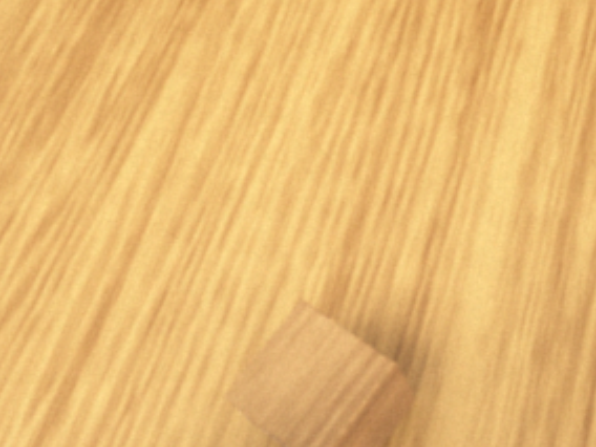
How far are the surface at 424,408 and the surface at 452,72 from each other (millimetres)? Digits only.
111
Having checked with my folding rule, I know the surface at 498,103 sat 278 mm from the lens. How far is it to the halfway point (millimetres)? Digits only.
139
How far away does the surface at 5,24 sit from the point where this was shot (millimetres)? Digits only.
356
